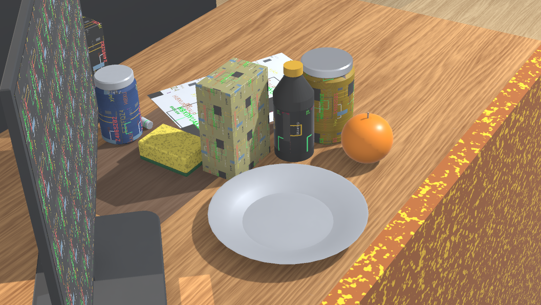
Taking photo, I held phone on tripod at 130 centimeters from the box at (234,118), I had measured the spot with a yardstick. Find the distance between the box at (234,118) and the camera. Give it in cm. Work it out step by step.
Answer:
Distance = 130.0 cm, as given
Answer: 130.0 cm
